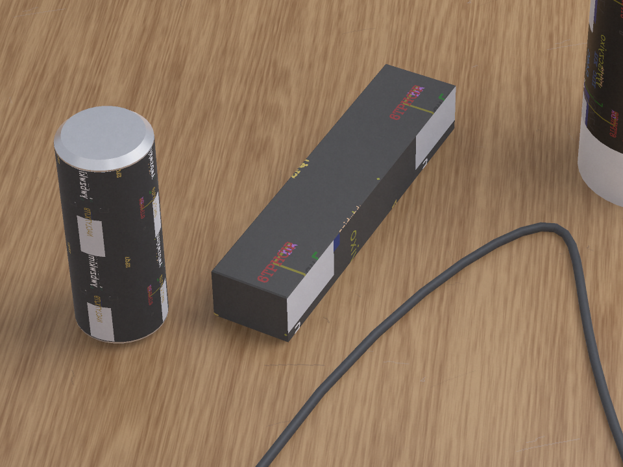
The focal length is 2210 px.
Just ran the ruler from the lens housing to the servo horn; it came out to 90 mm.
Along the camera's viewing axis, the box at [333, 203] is 1269 mm out.
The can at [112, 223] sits 1171 mm from the camera.
